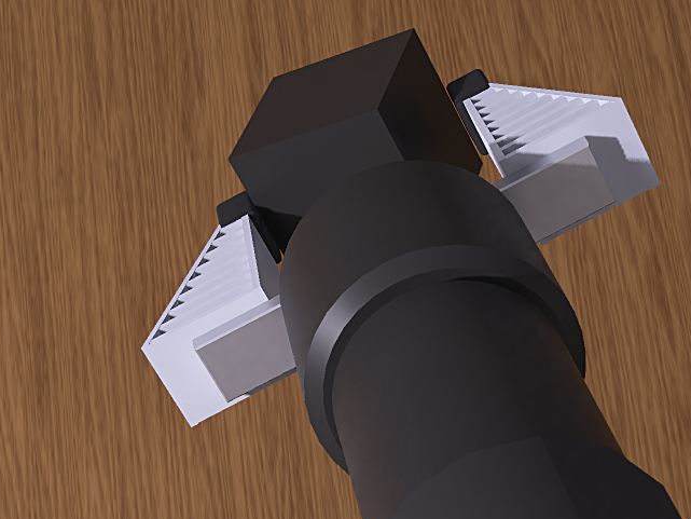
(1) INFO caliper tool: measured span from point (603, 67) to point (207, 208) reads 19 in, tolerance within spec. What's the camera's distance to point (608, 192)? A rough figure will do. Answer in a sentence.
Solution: The depth is 25 in.
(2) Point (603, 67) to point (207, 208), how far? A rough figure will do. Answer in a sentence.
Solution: You said it's 19 in.
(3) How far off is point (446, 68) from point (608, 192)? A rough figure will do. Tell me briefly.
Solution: 65 in
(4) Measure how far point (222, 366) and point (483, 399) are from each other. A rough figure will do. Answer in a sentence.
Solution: I get 7 in.
